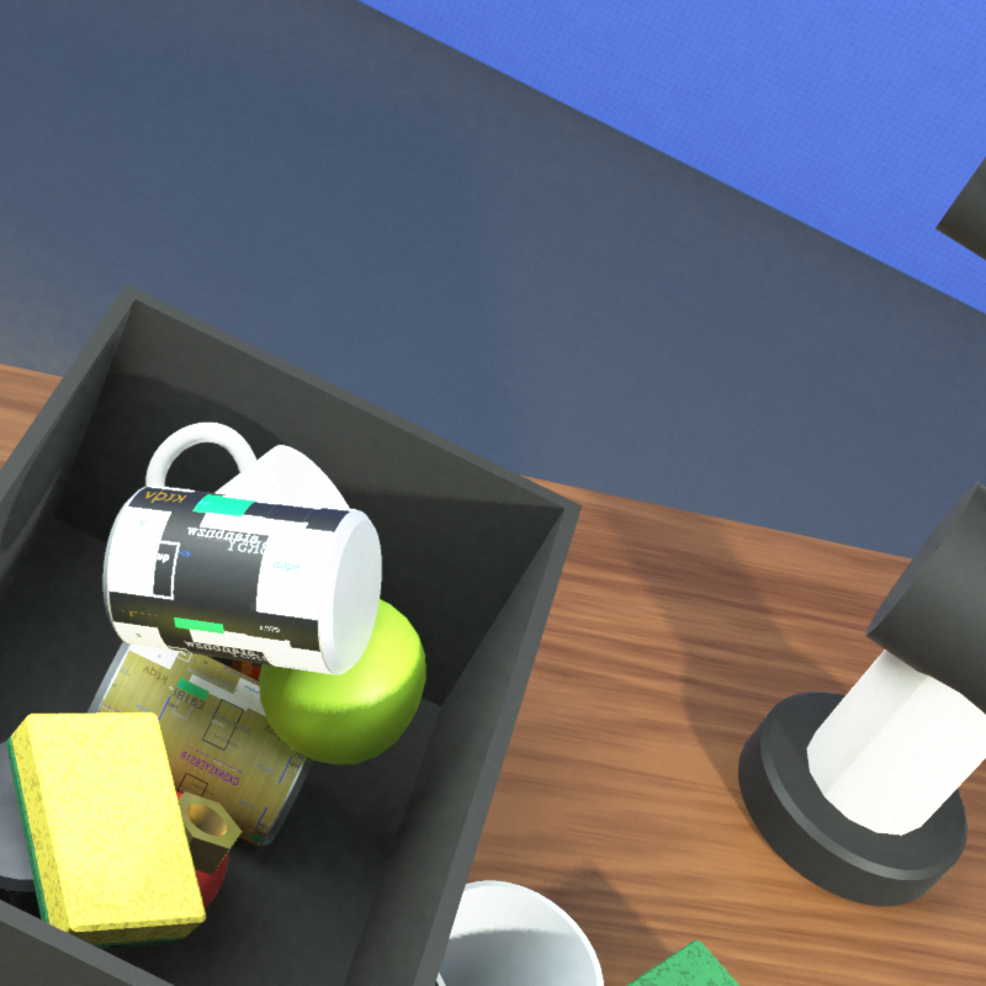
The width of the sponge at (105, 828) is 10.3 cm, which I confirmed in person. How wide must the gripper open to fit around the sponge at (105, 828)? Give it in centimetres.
10.3 cm
